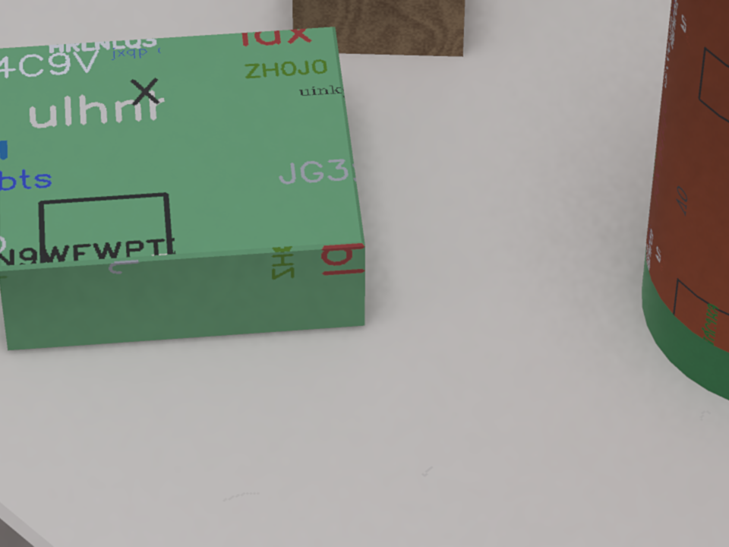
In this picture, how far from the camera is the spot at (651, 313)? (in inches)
25.9 in
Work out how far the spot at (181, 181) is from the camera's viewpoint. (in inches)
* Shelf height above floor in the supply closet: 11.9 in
25.9 in
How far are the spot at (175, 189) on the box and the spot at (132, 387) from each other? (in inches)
1.8 in
